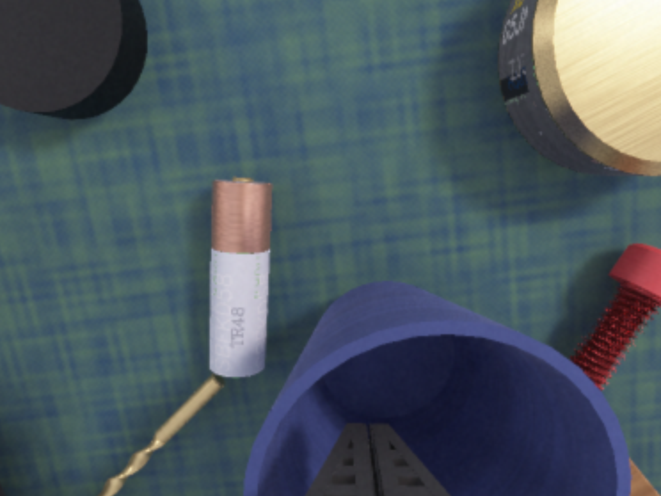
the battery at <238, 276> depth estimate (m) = 0.152
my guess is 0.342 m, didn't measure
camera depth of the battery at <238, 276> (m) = 0.152
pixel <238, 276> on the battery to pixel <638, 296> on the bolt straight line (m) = 0.143
